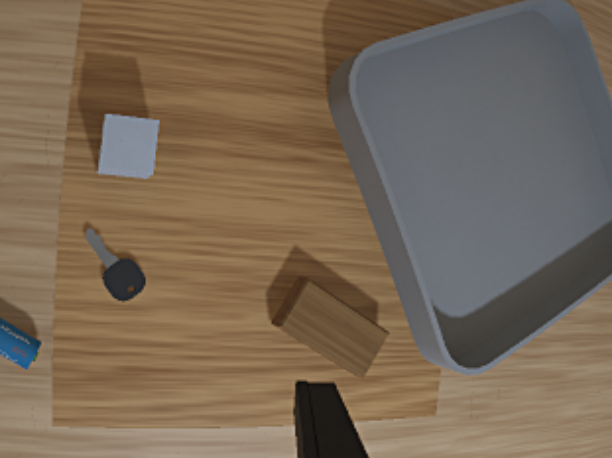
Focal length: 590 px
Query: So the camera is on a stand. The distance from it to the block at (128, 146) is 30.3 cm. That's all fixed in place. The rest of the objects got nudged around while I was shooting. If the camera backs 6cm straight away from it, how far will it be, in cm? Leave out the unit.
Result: 36.3
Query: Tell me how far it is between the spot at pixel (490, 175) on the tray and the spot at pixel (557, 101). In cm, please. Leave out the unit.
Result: 10.4
